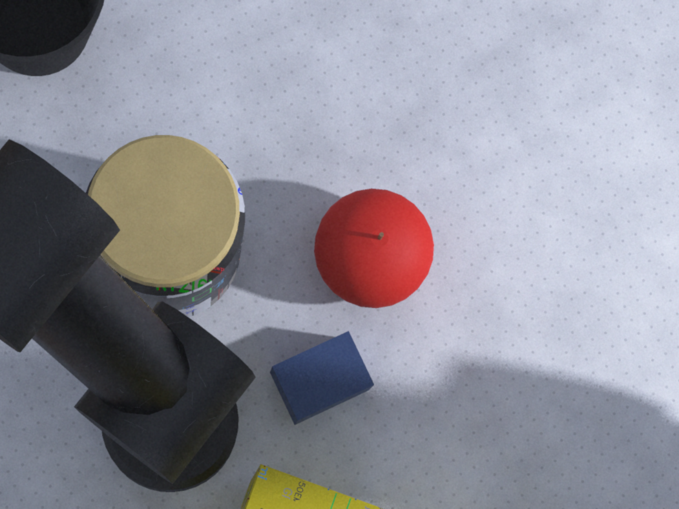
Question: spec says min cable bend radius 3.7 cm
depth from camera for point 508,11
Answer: ~107.9 cm

